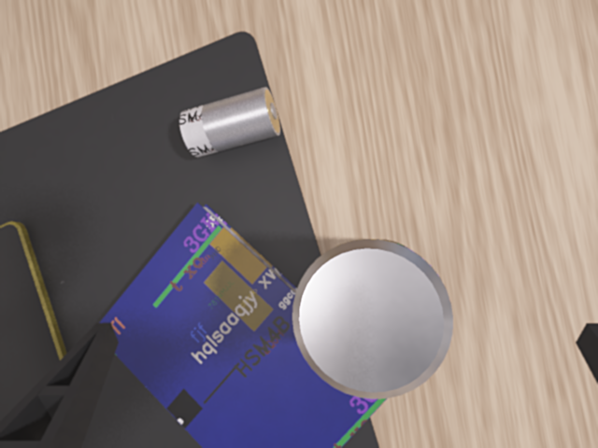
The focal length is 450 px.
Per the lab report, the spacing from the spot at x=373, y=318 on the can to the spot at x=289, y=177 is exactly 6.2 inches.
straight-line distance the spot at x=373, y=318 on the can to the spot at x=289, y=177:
6.2 inches
